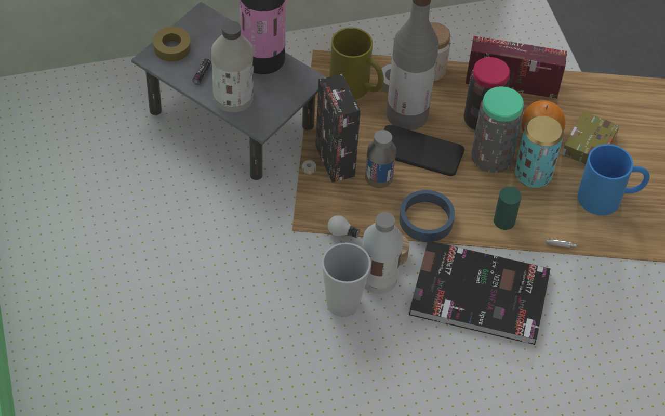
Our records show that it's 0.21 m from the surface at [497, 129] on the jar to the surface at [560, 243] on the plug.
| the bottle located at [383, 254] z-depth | 2.11 m |
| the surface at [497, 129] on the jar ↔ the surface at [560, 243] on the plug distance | 0.21 m |
